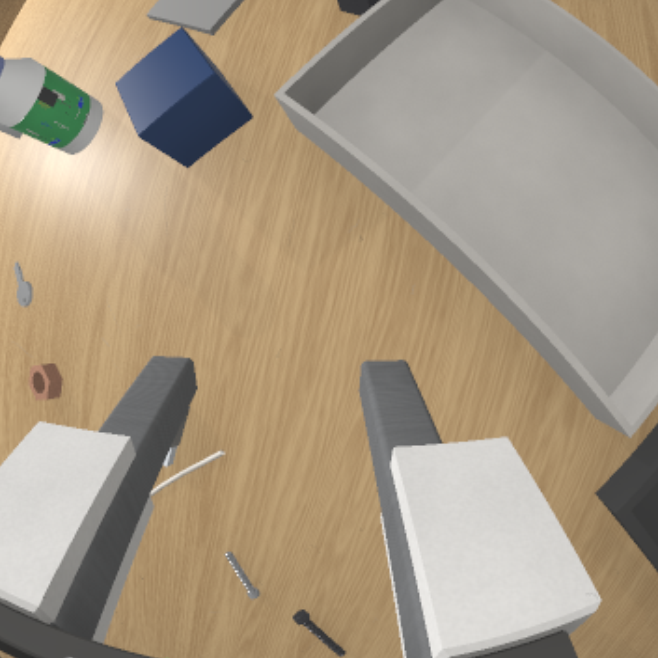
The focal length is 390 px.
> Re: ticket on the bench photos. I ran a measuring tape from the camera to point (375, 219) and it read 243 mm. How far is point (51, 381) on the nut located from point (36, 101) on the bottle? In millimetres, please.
It comes to 249 mm.
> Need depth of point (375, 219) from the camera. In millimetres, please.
The depth is 243 mm.
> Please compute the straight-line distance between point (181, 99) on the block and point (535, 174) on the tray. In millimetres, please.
235 mm
